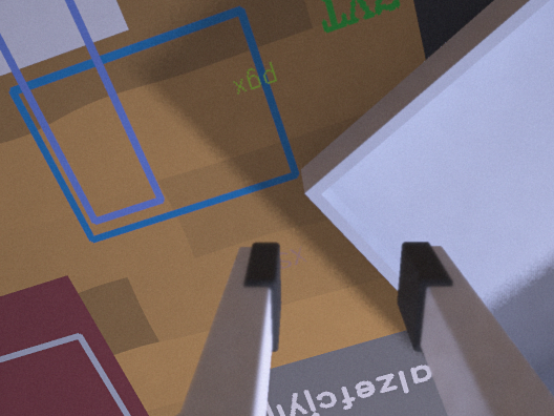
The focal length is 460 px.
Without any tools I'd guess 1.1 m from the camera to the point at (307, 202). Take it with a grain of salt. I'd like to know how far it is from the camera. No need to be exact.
0.19 m
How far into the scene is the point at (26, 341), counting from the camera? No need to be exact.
0.21 m
